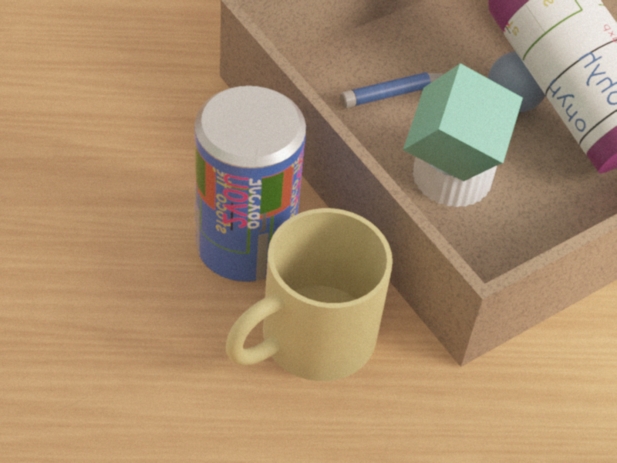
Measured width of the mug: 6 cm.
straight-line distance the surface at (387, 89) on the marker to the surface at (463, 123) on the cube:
12 cm
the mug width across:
6 cm
